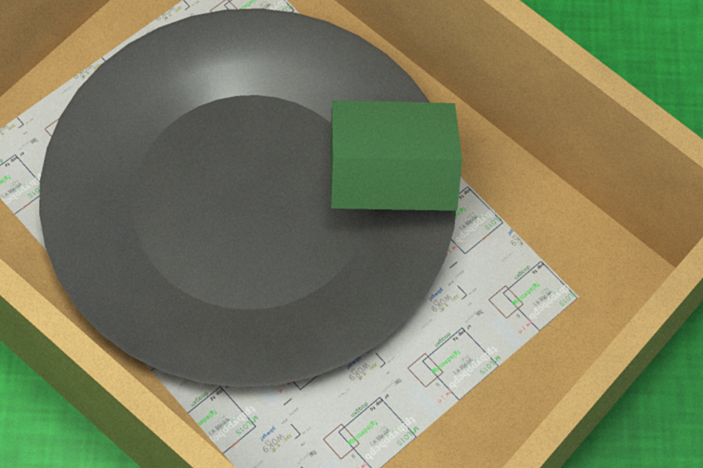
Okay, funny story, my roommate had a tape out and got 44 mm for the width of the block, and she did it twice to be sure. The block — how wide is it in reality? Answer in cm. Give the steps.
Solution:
Actual span = 4.4 cm (from the question)
No estimate is needed, so the answer is 4.4 cm.
